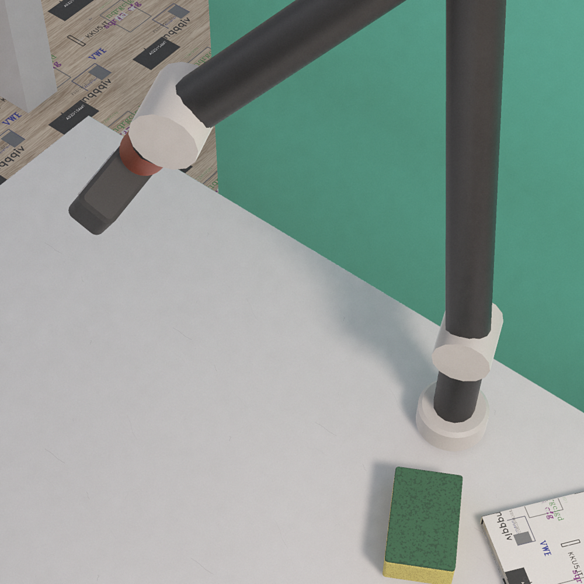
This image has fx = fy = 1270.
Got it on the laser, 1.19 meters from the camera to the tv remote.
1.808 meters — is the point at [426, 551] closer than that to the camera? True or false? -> True.
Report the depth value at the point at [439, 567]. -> 1.223 meters.
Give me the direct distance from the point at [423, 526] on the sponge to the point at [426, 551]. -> 0.027 meters.
